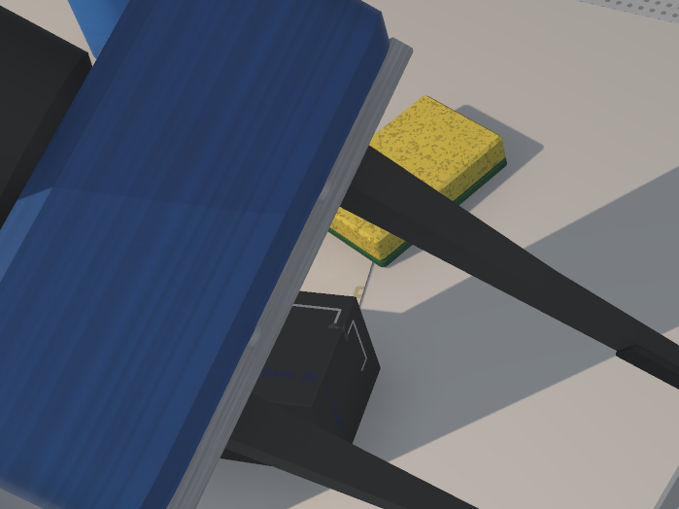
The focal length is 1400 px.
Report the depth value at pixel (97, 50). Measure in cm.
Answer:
Roughly 105.4 cm from the viewpoint.
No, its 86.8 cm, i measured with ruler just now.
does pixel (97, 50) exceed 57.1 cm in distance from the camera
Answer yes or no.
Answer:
yes
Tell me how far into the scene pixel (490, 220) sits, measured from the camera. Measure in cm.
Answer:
70.7 cm.
